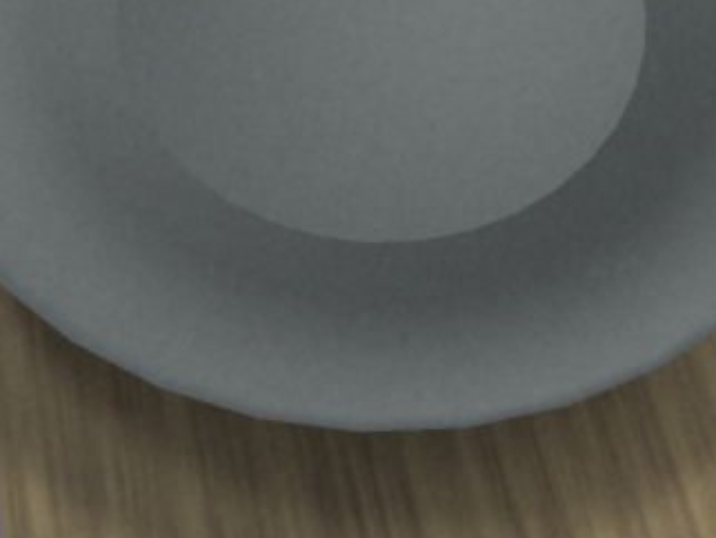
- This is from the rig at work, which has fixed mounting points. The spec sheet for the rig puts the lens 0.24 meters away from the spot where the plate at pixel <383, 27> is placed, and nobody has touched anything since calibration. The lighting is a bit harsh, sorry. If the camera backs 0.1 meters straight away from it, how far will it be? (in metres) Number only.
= 0.34
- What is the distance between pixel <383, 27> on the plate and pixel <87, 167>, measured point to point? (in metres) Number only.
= 0.063
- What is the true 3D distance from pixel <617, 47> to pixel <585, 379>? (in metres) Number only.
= 0.076
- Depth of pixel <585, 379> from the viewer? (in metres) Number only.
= 0.193
